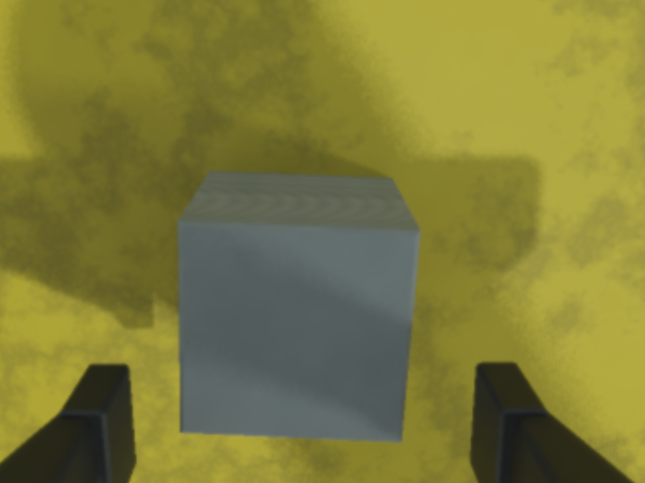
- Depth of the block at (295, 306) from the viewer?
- about 0.119 m
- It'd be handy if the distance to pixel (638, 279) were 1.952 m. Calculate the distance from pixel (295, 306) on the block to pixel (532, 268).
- about 0.069 m
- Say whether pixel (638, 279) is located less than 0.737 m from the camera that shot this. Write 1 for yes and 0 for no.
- 1
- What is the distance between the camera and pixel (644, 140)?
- about 0.153 m
